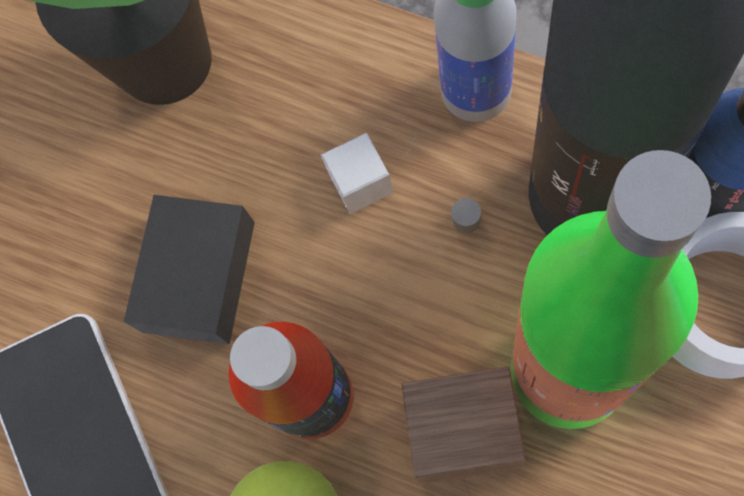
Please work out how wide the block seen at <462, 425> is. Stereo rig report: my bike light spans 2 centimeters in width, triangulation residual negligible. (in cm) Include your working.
Depth ≈ 49.4 cm
Edges: (409, 434), (517, 417)
Size in pixels = √((517 − 409)² + (434 − 417)²) = 109 px
Focal length ≈ 880 px
True size = depth × size in pixels / focal length = 49.4 × 109 / 880 = 6.1 cm
